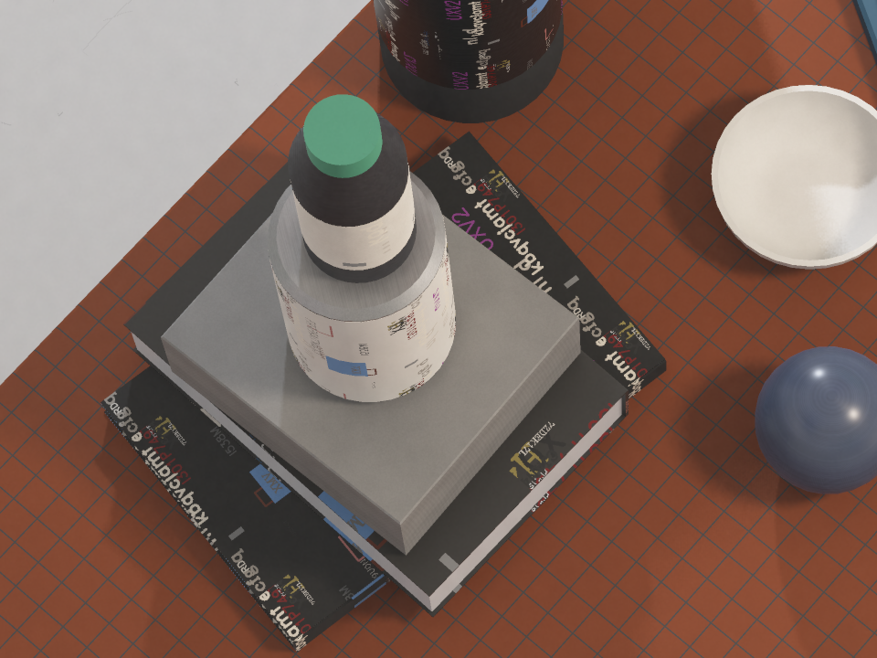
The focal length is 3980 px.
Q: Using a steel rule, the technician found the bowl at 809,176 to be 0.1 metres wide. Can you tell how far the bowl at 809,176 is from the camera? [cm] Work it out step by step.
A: Real size ≈ 10.0 cm (given)
Endpoints: (742, 109), (876, 243)
Apparent size = √((876 - 742)² + (243 - 109)²) = 190 px
Depth = focal length × real size / apparent size = 3980 × 10.0 / 190 = 209.5 cm
